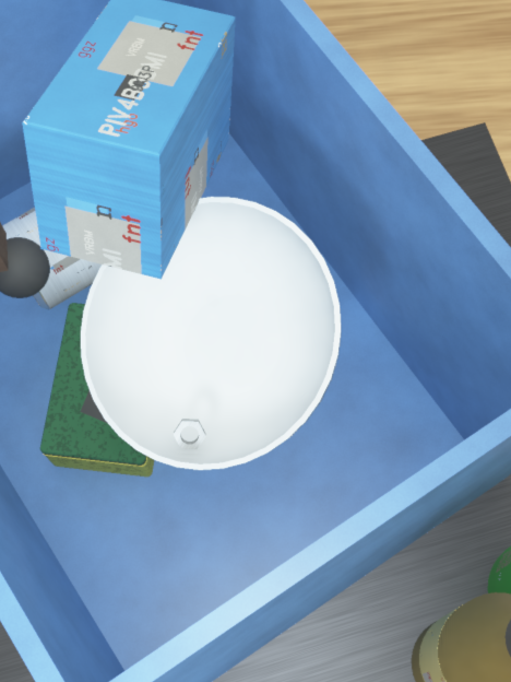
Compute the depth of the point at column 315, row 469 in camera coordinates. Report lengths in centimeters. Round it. Roughly 66 cm.
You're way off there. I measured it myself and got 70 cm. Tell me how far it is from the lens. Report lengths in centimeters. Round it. That's 70 cm.
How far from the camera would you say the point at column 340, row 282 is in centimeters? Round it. The depth is 75 cm.
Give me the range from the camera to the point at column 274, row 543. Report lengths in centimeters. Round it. The depth is 68 cm.
